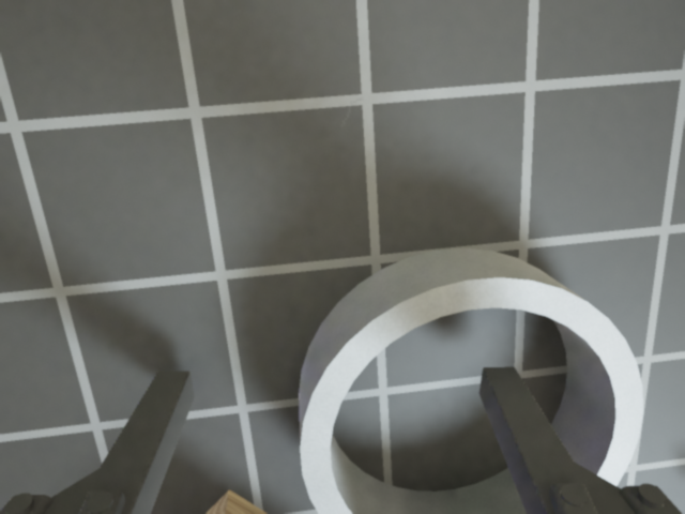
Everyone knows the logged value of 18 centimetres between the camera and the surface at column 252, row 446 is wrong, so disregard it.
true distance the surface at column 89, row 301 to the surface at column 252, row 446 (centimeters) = 6
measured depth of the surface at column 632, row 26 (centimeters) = 12
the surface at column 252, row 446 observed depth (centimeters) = 15
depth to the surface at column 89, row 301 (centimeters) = 13
